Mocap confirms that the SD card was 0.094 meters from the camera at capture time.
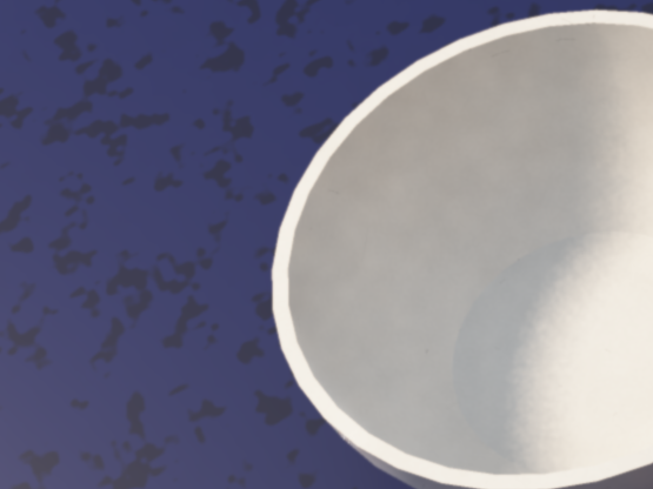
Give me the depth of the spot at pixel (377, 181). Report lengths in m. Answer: approximately 0.472 meters
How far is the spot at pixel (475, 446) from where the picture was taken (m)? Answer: approximately 0.46 meters
